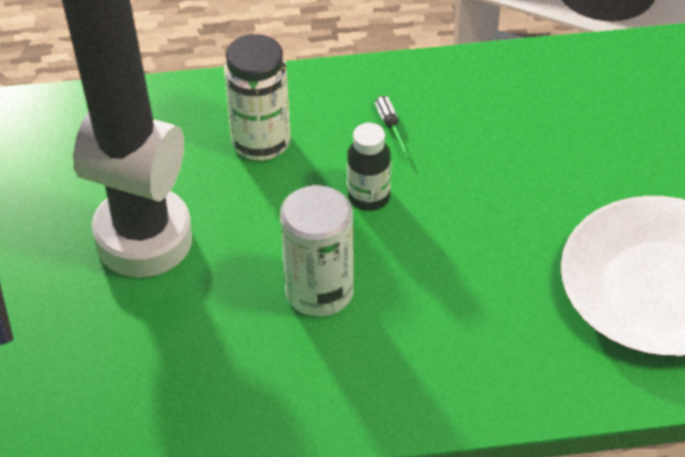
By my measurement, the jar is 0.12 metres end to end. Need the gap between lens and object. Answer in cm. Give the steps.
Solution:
Actual span = 12.0 cm (your figure)
Edge pixels: (252, 33), (261, 158)
Apparent span = √((261 − 252)² + (158 − 33)²) = 125 px
Focal length ≈ 1640 px
Depth = focal length × actual span / apparent span = 1640 × 12.0 / 125 = 157.4 cm
